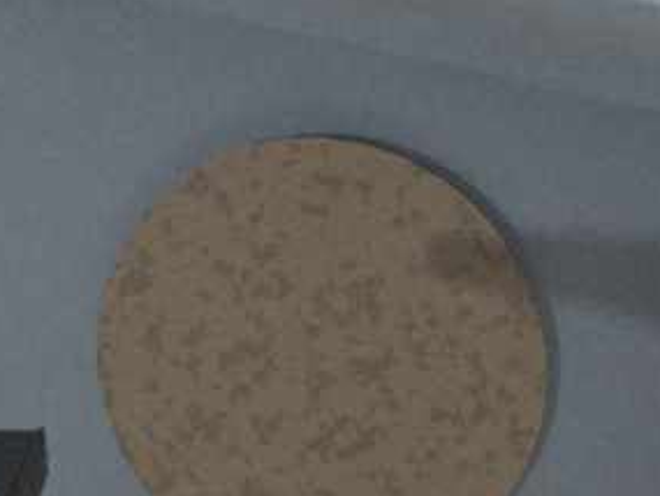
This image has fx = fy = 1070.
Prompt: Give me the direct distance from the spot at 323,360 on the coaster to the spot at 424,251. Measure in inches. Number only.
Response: 1.1

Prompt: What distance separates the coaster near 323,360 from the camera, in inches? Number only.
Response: 8.2

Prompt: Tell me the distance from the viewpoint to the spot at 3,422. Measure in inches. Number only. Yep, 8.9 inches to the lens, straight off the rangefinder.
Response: 8.9

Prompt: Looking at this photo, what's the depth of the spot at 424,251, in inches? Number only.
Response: 8

